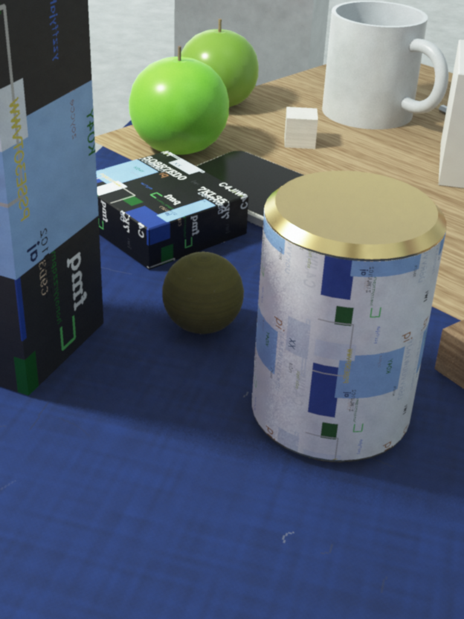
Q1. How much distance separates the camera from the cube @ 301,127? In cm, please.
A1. 68 centimetres

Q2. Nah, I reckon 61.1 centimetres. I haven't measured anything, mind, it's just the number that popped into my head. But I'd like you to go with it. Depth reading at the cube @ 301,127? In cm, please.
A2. 68 centimetres

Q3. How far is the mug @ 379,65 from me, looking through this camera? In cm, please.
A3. 69.8 centimetres

